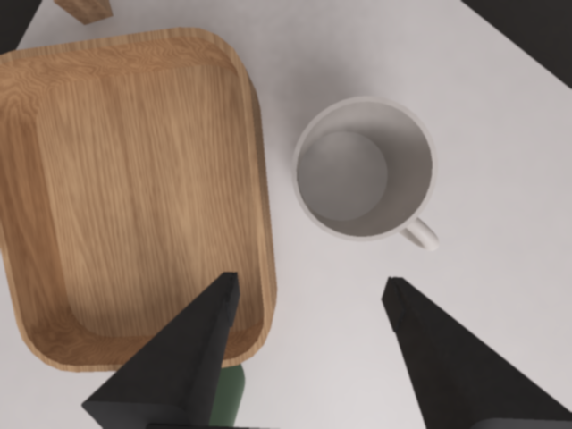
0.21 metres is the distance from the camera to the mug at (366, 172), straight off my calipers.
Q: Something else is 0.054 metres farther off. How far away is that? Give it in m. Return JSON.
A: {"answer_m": 0.264}
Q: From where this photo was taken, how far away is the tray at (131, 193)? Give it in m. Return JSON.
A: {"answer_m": 0.227}
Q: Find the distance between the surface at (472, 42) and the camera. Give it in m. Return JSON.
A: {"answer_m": 0.197}
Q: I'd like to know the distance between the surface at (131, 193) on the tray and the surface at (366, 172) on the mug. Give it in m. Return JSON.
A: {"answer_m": 0.218}
